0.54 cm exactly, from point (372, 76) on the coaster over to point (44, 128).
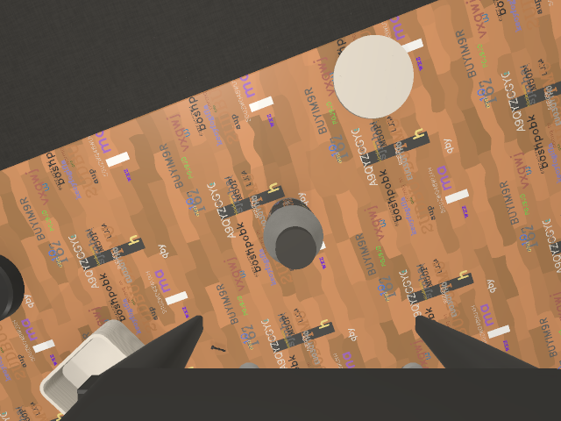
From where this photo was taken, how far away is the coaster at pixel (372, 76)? I'd say 36.2 cm.
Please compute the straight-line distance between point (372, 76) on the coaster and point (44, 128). It looks closer to 144.3 cm, so I'd double-check that 0.54 cm.
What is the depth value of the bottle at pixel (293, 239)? About 22.9 cm.
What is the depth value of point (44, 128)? Estimated at 130.1 cm.
